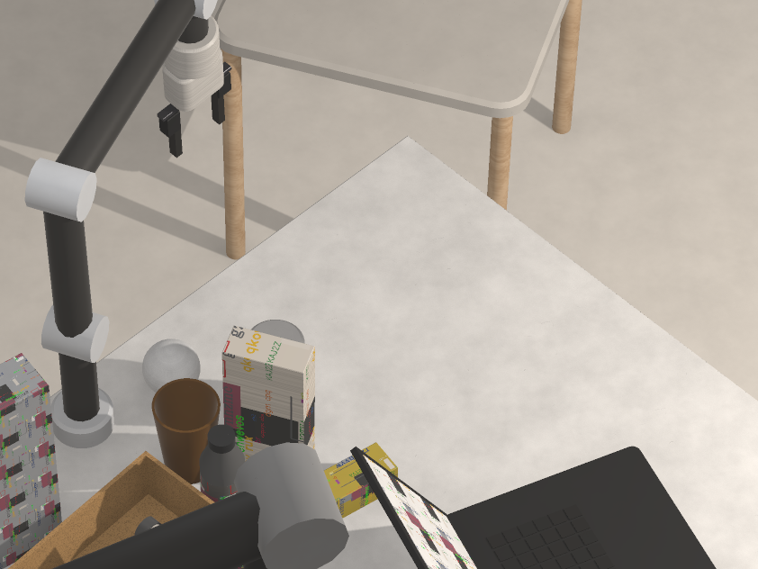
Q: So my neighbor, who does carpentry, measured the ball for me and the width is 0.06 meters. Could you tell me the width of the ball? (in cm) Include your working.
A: True span ≈ 6.0 cm, as given
So the width is 6.0 cm.
